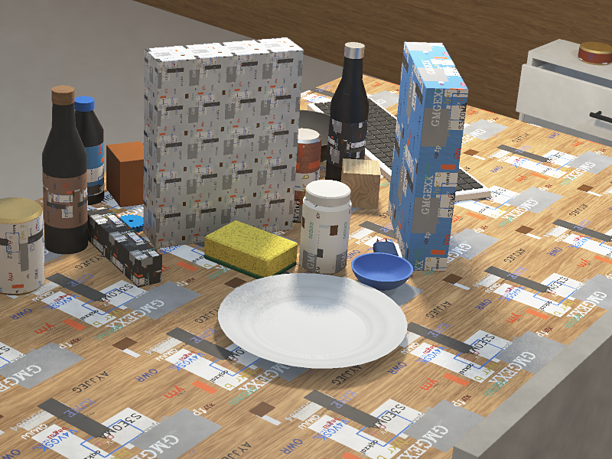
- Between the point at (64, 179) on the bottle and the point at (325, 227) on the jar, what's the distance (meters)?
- 0.36 m
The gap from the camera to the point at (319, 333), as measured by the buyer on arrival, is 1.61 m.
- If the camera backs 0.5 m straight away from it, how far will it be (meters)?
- 2.11 m
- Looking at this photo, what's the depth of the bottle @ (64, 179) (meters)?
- 1.72 m
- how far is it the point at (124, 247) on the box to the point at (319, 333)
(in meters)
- 0.3 m
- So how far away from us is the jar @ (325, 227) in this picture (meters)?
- 1.72 m
